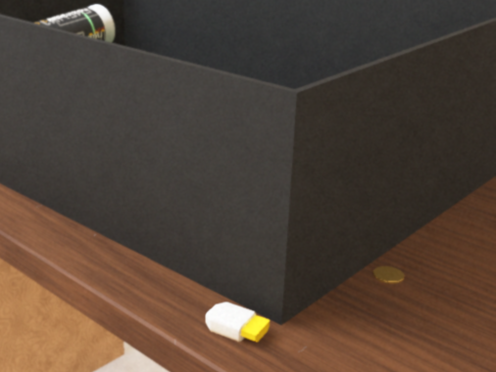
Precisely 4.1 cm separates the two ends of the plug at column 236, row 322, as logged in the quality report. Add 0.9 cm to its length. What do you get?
5 cm
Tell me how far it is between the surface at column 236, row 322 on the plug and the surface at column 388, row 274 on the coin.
Roughly 14.7 cm
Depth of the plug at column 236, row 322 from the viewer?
Roughly 50.4 cm
